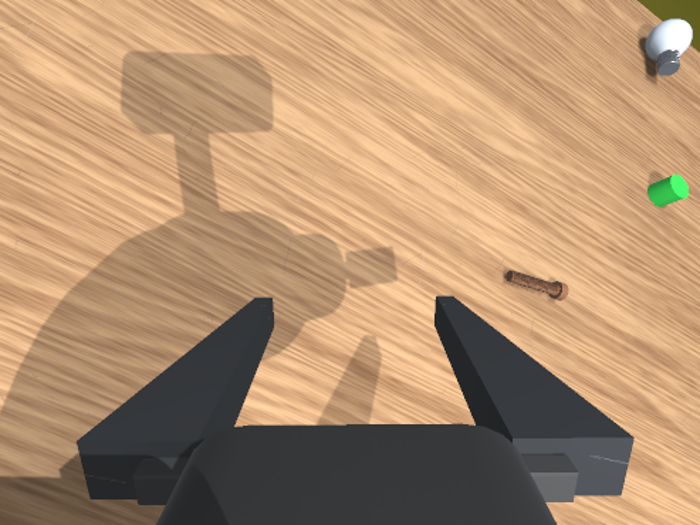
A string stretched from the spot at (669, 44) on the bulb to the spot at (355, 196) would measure 361 mm.
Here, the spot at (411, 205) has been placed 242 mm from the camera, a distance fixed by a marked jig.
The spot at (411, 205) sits 242 mm from the camera.
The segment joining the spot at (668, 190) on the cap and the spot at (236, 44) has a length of 320 mm.
